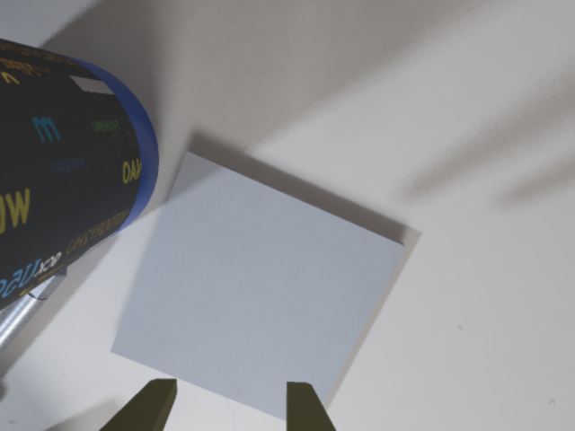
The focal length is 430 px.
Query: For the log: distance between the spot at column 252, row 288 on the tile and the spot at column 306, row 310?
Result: 0.018 meters
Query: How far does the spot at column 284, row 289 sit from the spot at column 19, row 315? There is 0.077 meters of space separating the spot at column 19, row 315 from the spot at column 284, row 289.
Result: 0.077 meters
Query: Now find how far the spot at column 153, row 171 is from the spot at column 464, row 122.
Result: 0.089 meters
